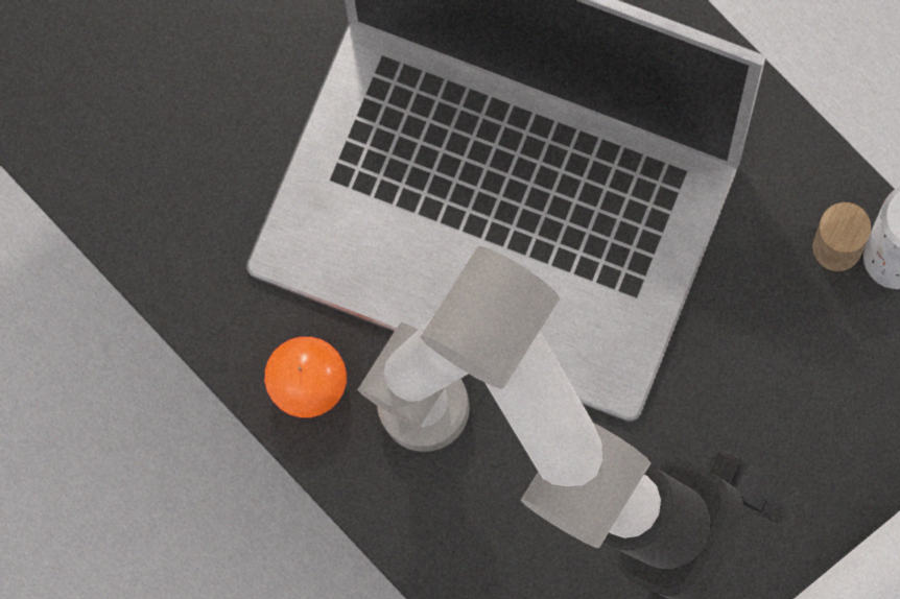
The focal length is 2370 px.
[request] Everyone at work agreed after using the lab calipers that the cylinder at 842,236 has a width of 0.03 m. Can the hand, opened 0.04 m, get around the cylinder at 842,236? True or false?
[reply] true
